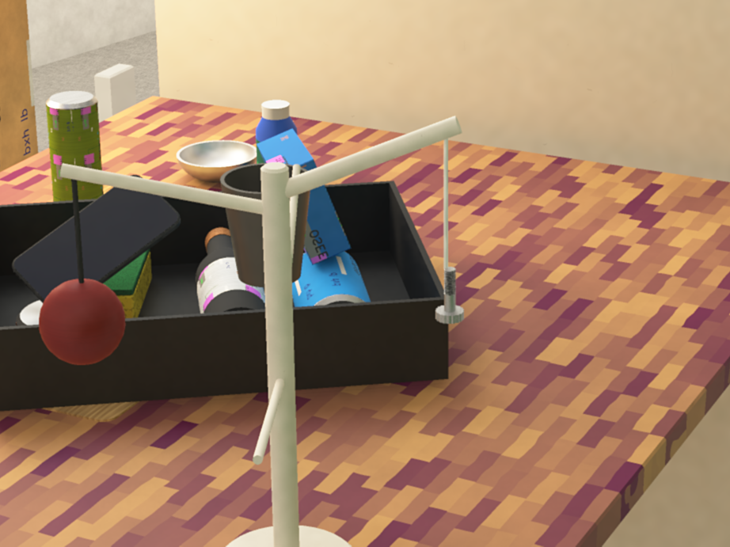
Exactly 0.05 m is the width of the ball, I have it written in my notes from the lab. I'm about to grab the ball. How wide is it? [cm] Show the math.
Real size ~ 5.0 cm (from the question)
Answer: 5.0 cm
